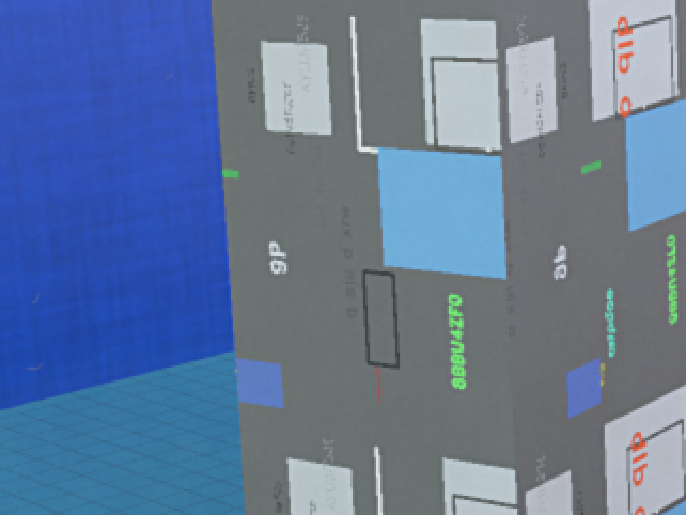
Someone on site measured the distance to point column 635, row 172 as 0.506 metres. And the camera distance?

It's 0.506 metres.

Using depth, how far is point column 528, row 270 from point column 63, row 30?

0.481 metres

